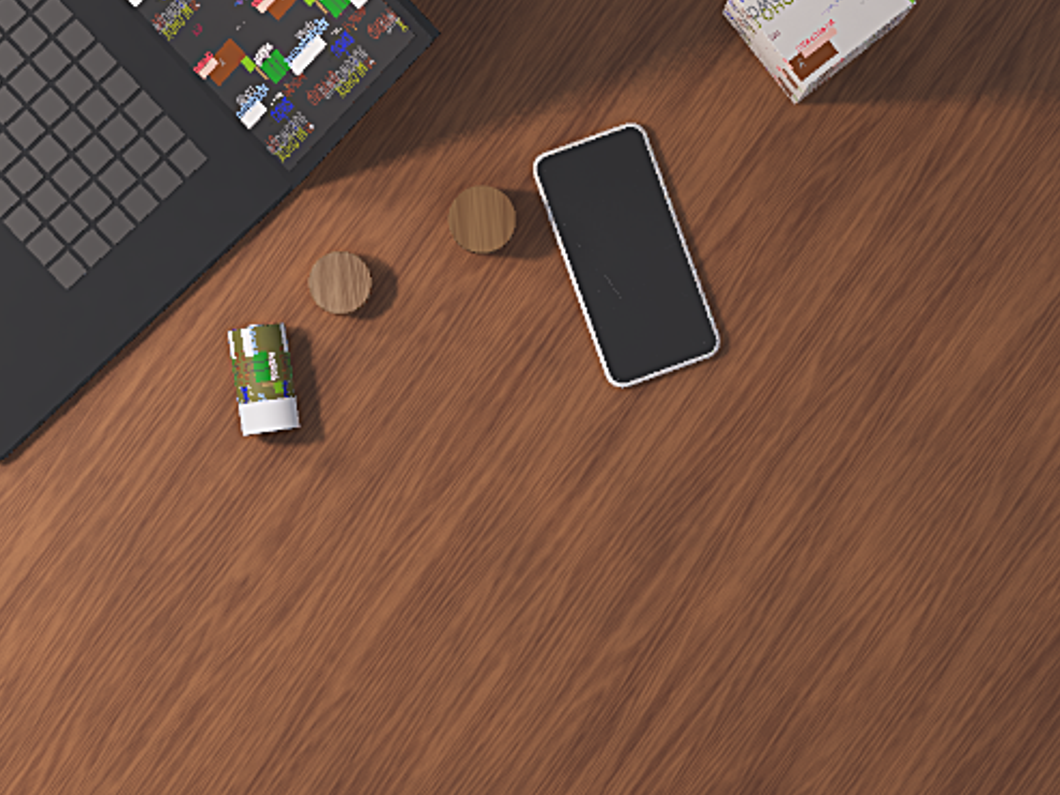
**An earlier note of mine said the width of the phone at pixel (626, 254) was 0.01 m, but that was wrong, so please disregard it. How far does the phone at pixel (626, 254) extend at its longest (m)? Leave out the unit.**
0.14

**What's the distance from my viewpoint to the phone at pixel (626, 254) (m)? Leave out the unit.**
5.35

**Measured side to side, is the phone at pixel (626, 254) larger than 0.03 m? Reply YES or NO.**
YES

